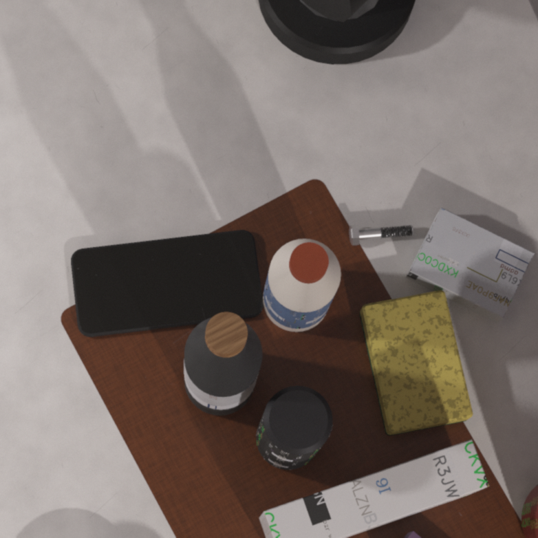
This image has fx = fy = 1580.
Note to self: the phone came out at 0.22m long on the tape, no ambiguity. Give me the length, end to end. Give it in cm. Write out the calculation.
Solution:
True span ≈ 22.0 cm (from the question)
There's nothing to calculate: the length is 22.0 cm.
